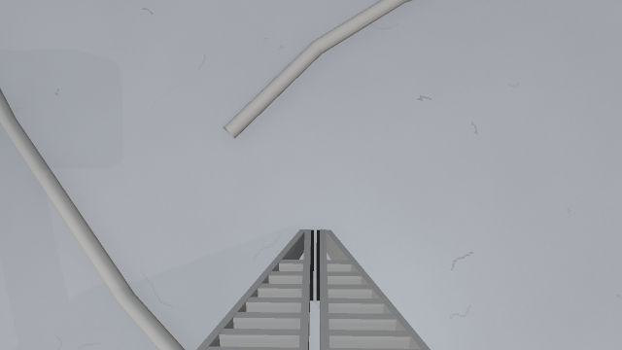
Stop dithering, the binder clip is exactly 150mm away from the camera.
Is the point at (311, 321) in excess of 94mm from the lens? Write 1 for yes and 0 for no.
1
